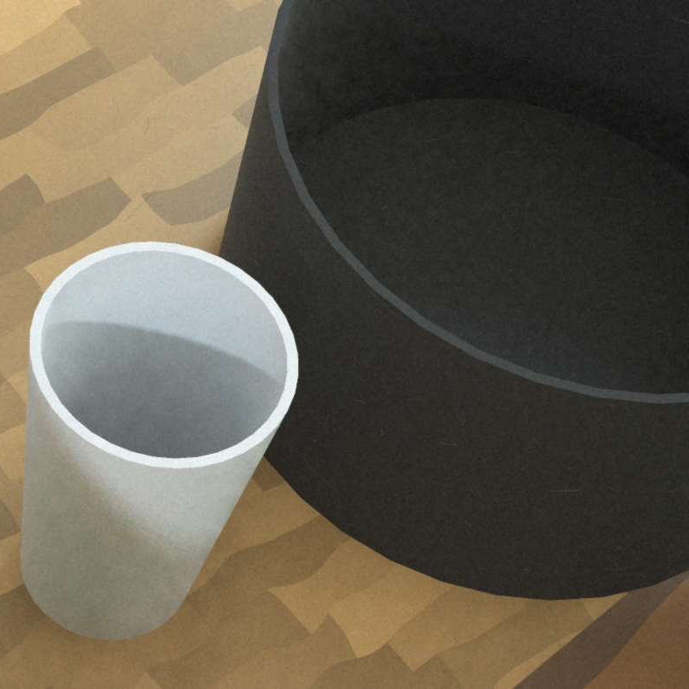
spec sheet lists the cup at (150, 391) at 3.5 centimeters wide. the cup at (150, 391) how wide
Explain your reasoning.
True span ≈ 3.5 cm (from the question)
Answer: 3.5 cm
